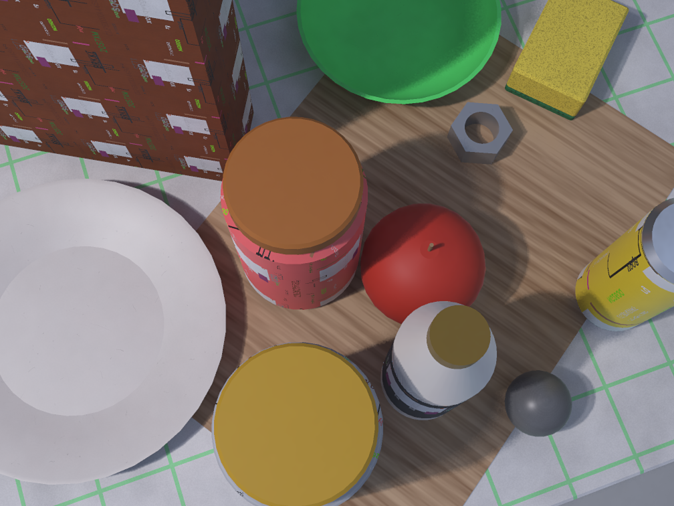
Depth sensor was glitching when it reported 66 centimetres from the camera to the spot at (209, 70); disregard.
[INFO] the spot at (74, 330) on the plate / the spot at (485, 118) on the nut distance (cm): 32.7
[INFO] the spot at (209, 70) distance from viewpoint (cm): 44.3
